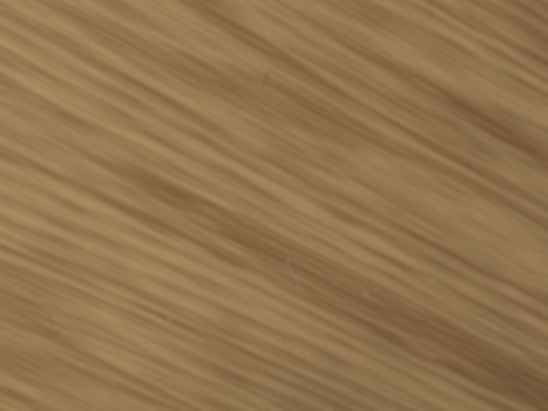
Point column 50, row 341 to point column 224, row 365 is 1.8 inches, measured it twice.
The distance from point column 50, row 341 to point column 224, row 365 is 1.8 inches.
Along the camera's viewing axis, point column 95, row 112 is 8.4 inches out.
